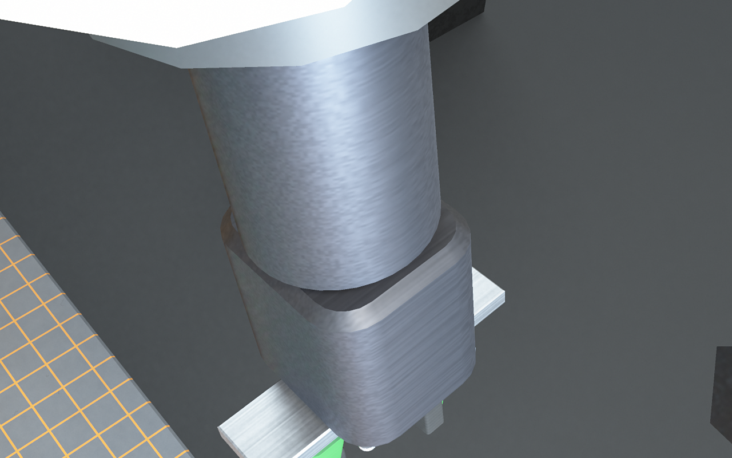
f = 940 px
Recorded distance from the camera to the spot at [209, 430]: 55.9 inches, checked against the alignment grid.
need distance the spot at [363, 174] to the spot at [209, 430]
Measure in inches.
I get 51.8 inches.
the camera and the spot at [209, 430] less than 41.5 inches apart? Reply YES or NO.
NO.
